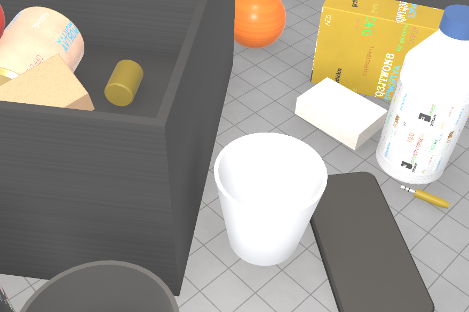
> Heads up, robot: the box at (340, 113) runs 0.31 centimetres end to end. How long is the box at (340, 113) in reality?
About 7.9 centimetres, going by the photo. Is 0.31 centimetres a typo?
